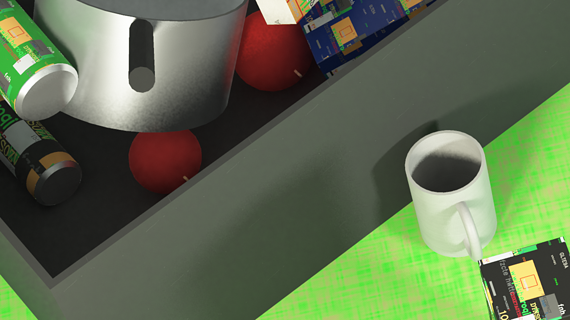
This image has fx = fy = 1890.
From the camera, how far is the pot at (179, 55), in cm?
171
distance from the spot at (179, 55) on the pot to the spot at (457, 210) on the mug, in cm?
29
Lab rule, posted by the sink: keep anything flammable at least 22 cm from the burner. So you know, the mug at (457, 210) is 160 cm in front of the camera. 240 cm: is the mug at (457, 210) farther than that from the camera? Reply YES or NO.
NO
